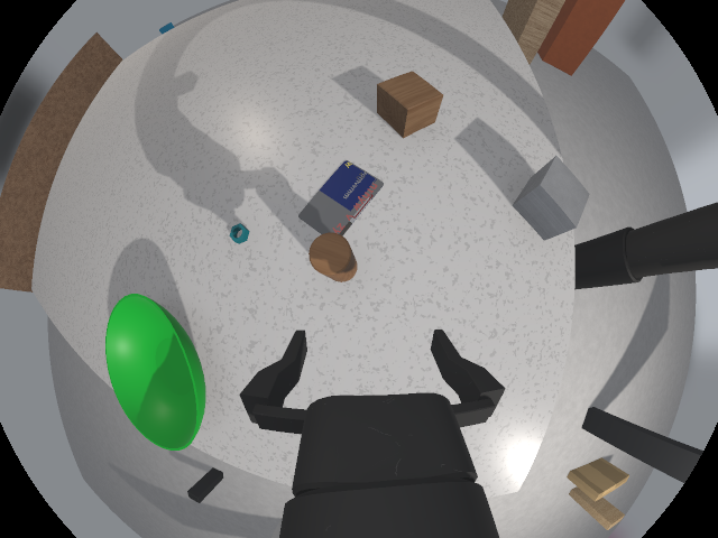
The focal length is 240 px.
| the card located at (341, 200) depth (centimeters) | 25.1 |
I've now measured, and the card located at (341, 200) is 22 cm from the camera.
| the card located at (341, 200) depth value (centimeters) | 22 |
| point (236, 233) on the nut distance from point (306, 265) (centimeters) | 8.3 |
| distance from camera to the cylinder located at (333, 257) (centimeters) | 15.1 |
